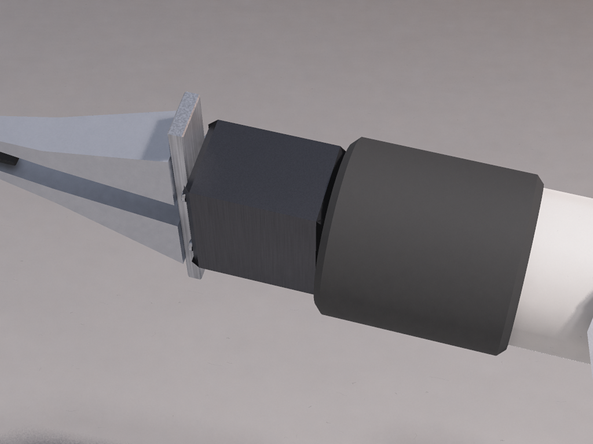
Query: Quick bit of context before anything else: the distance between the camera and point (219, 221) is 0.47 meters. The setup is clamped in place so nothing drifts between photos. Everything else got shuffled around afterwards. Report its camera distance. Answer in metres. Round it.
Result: 0.47 meters.
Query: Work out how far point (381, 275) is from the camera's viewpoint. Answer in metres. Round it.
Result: 0.45 meters.
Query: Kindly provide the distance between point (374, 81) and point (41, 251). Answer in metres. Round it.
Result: 0.74 meters.
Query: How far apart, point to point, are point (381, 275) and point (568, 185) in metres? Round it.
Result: 0.85 meters.
